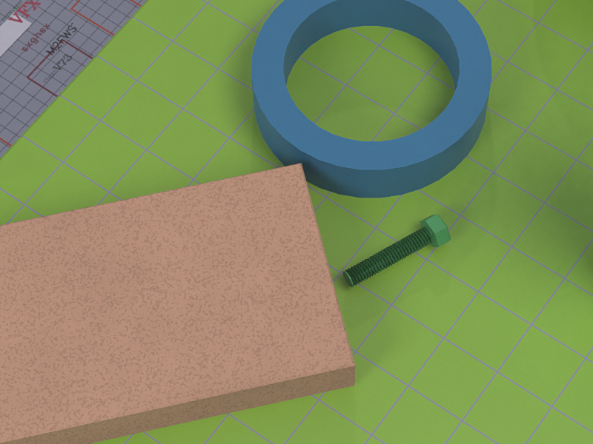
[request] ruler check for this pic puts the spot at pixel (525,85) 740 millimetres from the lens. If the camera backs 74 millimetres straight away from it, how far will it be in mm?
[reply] 814
